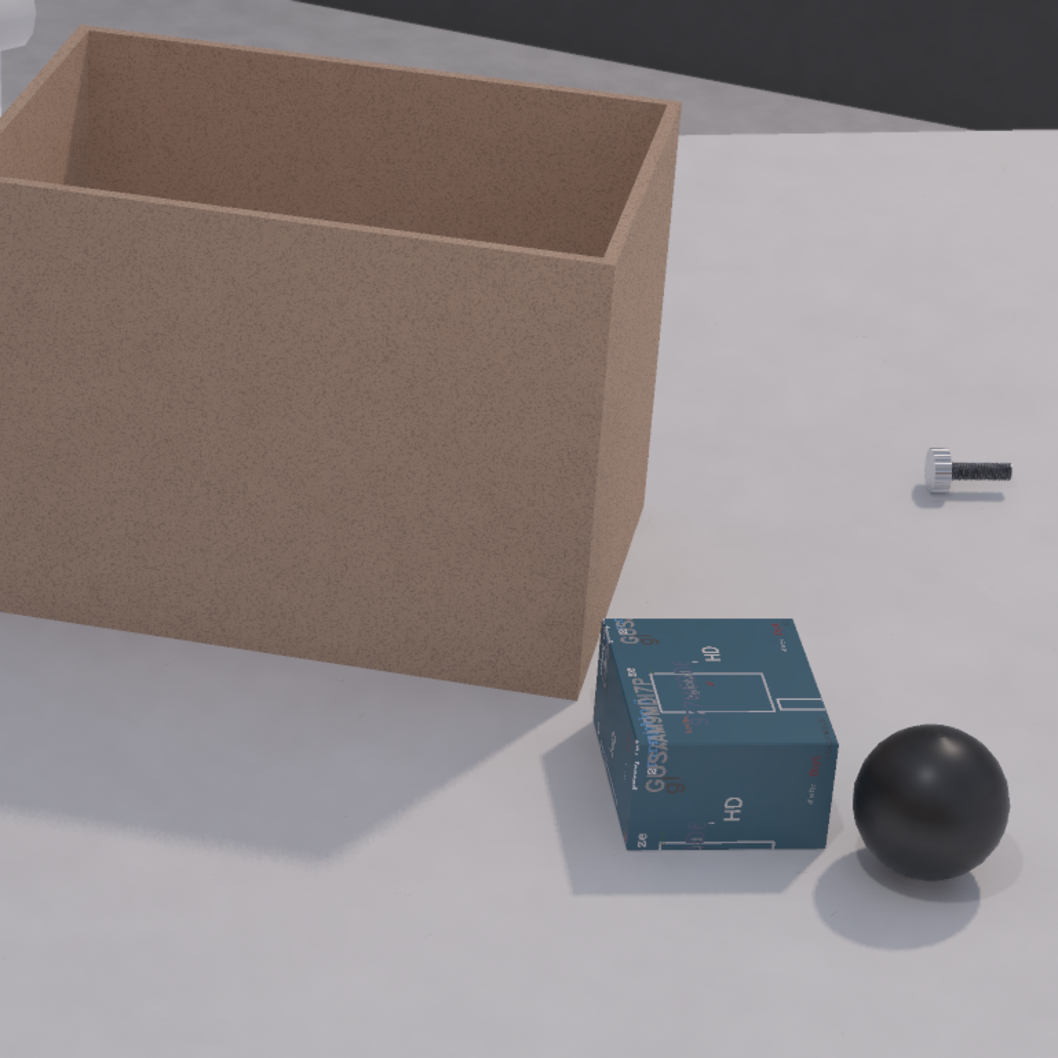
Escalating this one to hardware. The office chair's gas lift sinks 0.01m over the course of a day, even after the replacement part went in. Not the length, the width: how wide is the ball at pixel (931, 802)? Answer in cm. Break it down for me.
Distance ≈ 151.5 cm
Opposite edges: (875, 747), (986, 858)
Size in the image = sqrt((986 - 875)^2 + (858 - 747)^2) = 157 px
Focal length ≈ 3590 px
Real size = distance * size in the image / focal length = 151.5 * 157 / 3590 = 6.6 cm
